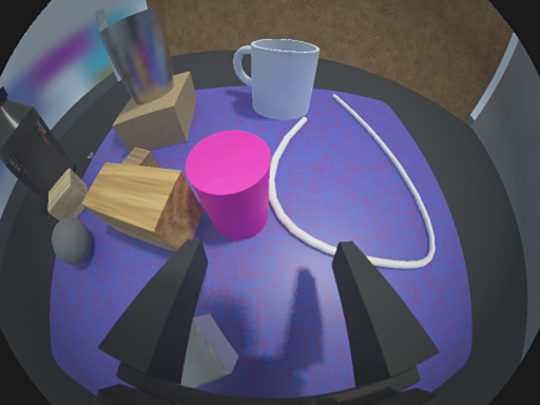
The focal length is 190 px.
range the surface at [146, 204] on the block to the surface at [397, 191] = 192 mm
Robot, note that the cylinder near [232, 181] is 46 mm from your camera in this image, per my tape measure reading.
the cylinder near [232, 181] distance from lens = 46 mm
